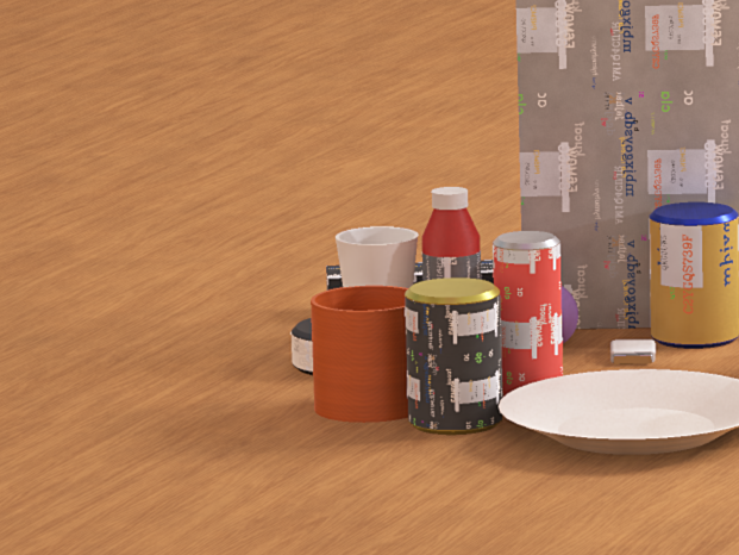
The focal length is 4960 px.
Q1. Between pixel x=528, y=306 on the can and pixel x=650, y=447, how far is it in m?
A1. 0.2 m

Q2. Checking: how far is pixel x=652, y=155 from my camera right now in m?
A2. 4.14 m.

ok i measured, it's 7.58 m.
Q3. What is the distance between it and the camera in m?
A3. Using the given value, 7.58 m.

